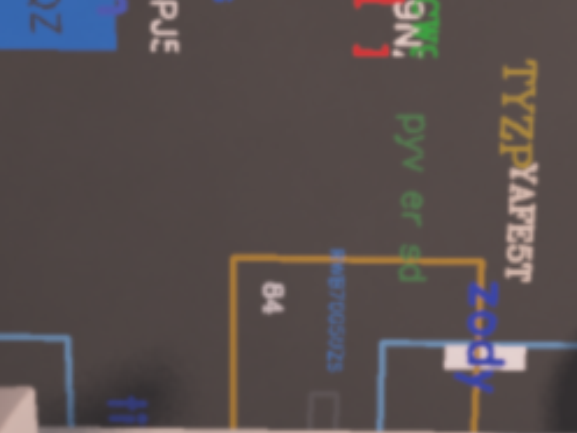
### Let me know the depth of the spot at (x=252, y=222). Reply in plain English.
That's 13 inches.

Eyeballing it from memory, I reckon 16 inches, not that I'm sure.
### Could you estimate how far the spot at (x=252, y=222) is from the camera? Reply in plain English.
Around 13 inches.

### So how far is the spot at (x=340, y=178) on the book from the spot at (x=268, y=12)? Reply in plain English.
About 2.2 inches.

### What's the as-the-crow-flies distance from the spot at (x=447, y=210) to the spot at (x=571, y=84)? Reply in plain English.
That's roughly 2.1 inches.

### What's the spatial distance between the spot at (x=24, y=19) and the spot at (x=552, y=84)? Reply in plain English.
Close to 6.2 inches.

